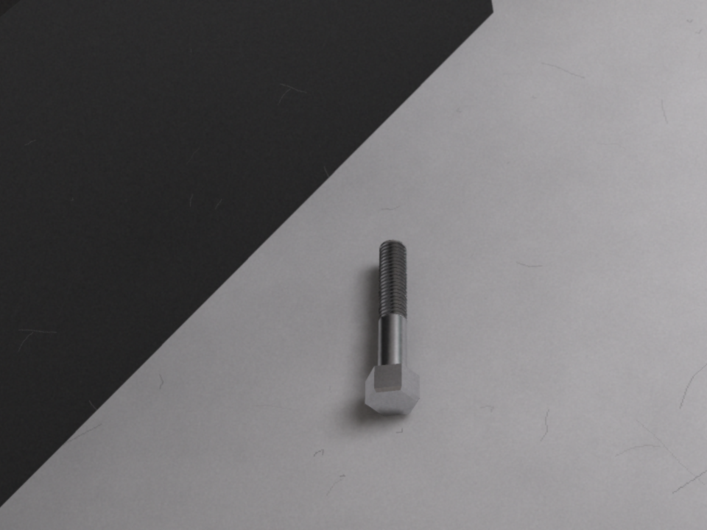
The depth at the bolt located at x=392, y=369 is 35 cm.
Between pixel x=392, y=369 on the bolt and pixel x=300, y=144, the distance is 8 cm.
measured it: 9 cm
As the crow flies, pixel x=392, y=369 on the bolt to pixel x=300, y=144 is 9 cm.
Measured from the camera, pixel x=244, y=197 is 41 cm away.
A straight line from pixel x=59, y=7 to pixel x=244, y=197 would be 10 cm long.
